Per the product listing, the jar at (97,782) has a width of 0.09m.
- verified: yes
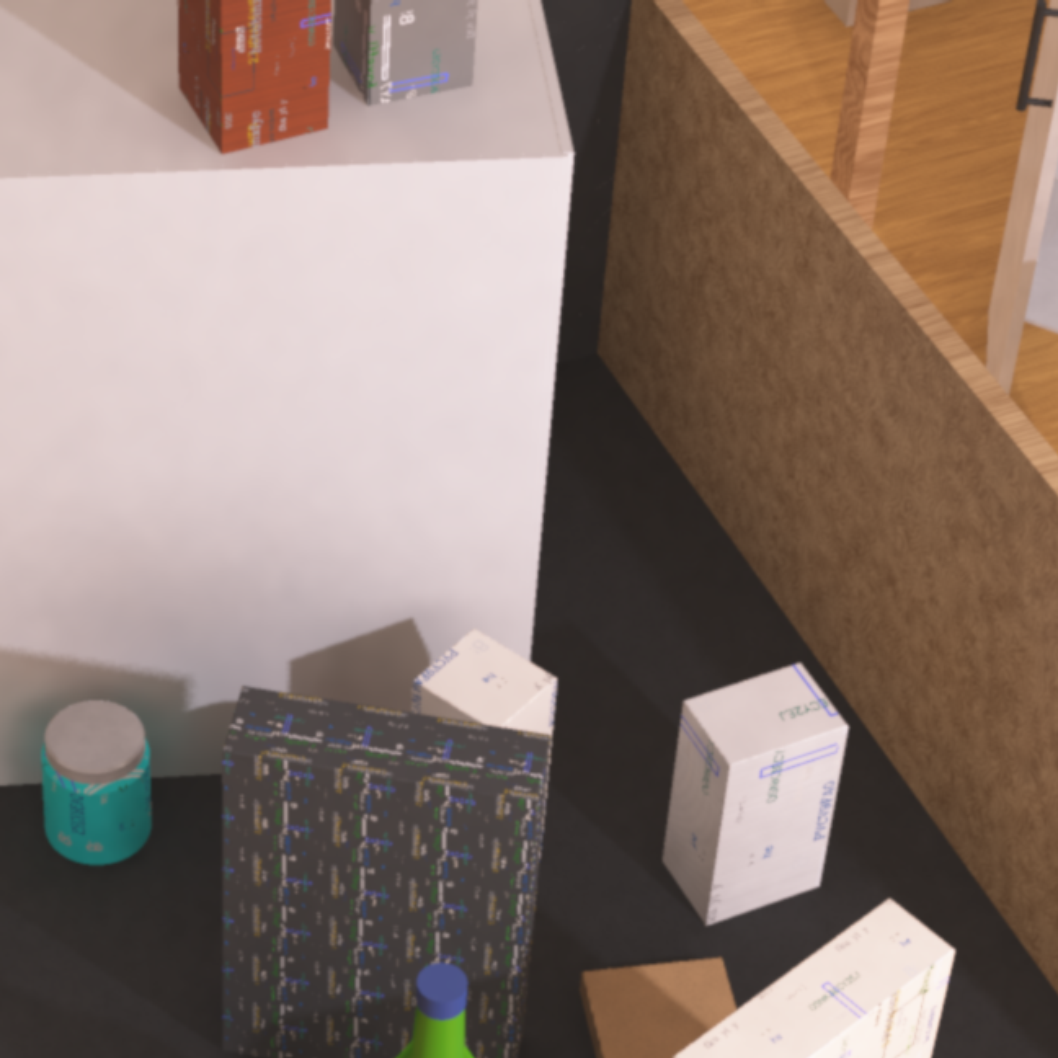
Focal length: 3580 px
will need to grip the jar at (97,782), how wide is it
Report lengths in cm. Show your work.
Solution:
Actual span = 9.0 cm (given)
There's nothing to calculate: the width is 9.0 cm.
